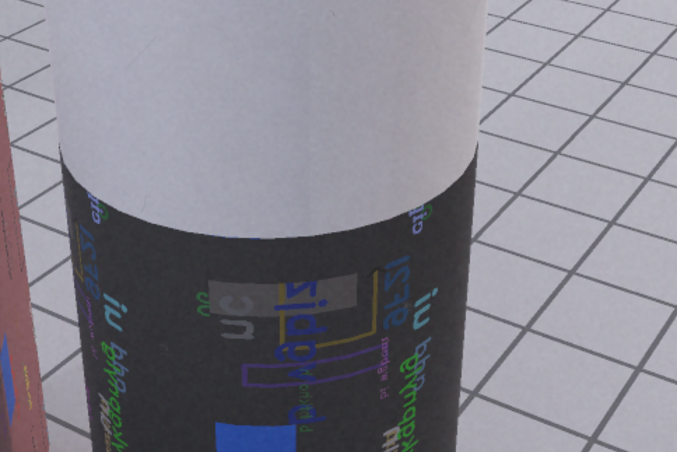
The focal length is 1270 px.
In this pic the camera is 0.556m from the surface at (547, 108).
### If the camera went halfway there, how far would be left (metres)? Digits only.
0.278

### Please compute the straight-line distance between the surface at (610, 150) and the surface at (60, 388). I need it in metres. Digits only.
0.25

